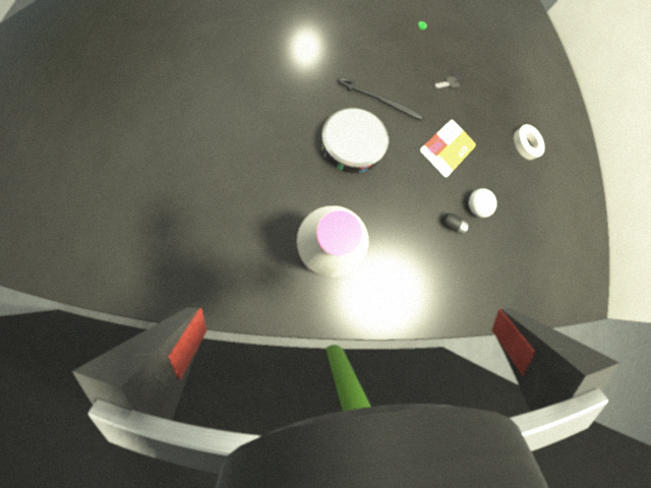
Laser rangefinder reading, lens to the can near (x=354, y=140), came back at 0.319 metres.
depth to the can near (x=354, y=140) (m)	0.319
